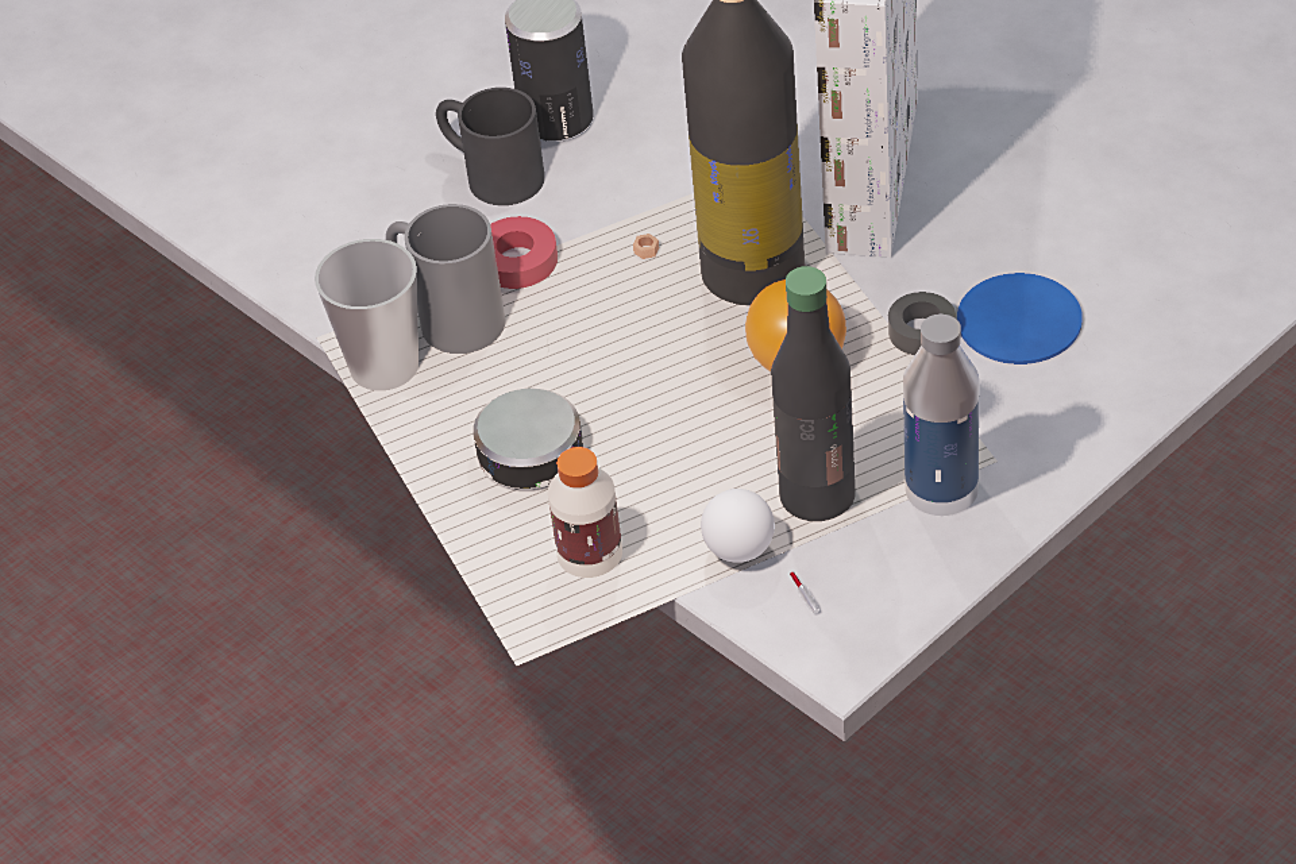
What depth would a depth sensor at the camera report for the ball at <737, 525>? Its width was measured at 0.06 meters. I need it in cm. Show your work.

Real span = 6.0 cm (from the question)
Edge pixels: (701, 525), (774, 525)
Apparent span = 774 - 701 = 73 px
Focal length ~ 3060 px
Distance = focal length * real span / apparent span = 3060 * 6.0 / 73 = 251.5 cm
